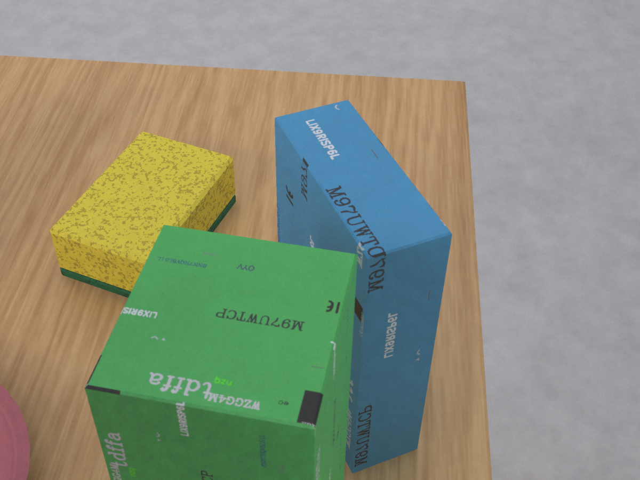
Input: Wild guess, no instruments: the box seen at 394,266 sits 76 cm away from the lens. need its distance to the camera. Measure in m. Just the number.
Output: 0.353
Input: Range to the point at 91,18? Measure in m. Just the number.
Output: 2.257
